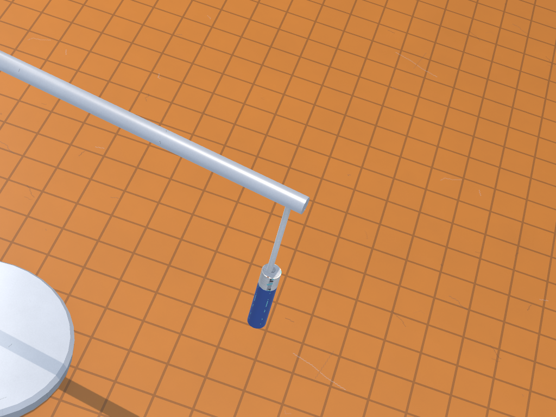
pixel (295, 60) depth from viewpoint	42.4 inches.
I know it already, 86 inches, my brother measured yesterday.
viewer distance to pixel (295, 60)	86 inches.
